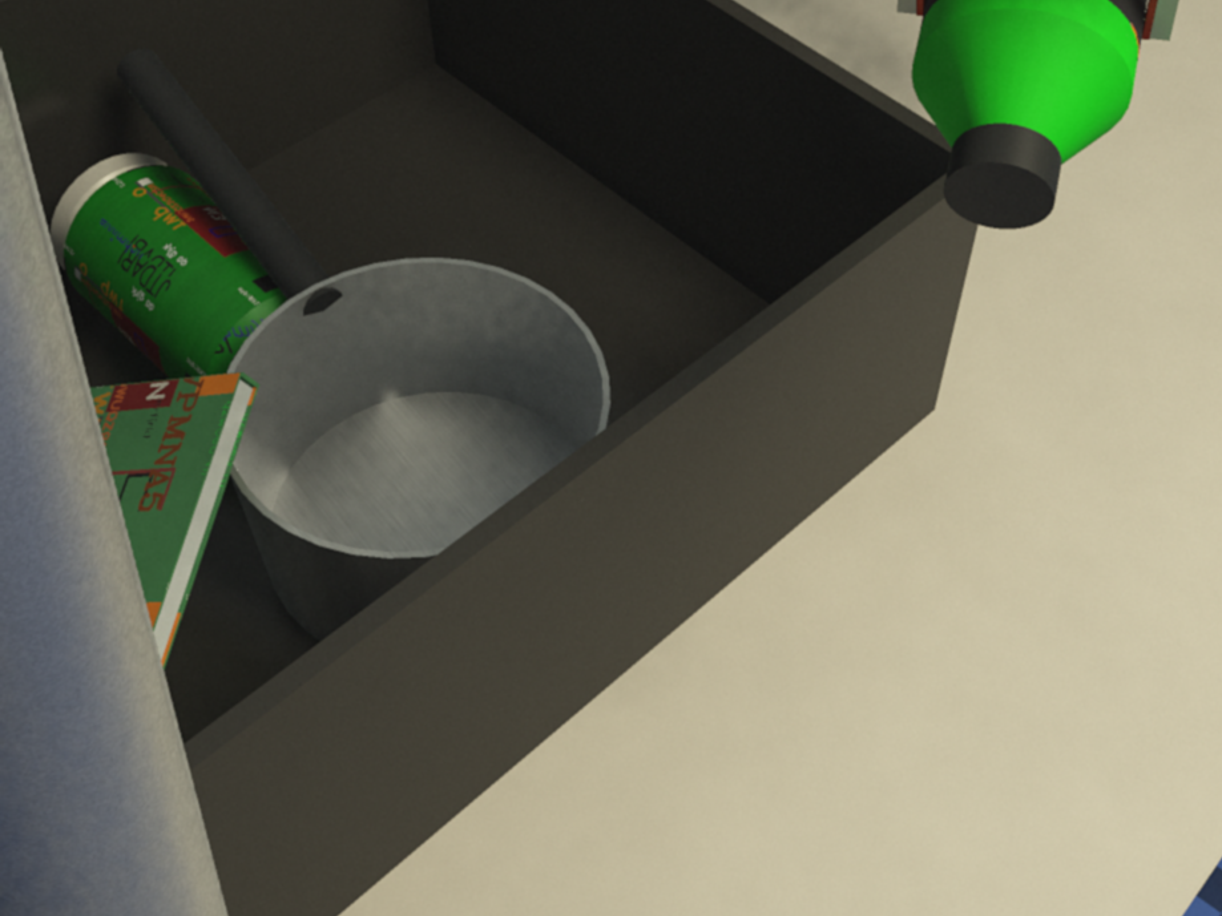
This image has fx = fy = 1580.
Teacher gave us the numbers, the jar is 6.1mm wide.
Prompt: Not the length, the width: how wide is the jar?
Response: I think there's been a mix-up: it looks like 77mm, not 6.1mm.

